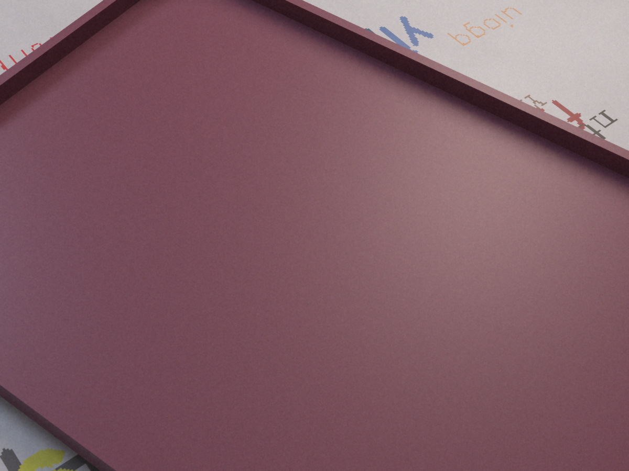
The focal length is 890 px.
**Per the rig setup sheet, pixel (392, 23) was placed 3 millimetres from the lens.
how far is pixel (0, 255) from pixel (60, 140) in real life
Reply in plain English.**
48 millimetres or so.

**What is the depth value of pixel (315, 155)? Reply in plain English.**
It's 292 millimetres away.

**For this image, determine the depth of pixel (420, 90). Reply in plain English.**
312 millimetres from the camera.

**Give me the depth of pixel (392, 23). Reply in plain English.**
Roughly 339 millimetres. The 3 millimetres figure must have the wrong number or unit.

